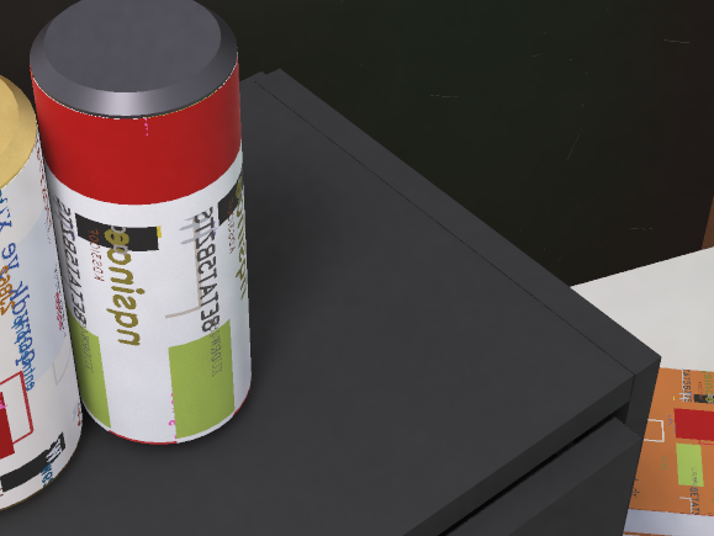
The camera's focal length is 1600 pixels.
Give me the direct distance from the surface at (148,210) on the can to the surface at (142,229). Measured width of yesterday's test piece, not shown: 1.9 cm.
0.7 cm
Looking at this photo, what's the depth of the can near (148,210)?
41.4 cm
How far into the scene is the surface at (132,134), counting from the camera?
39.7 cm
